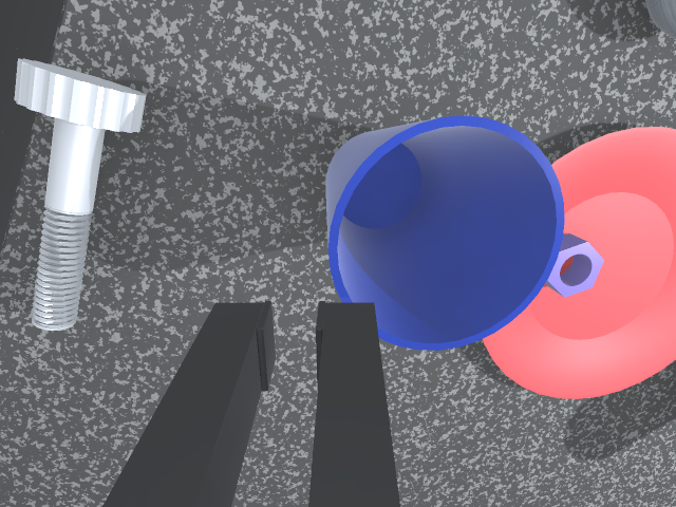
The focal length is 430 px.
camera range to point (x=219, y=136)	0.225m
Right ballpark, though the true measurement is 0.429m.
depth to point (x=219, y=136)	0.429m
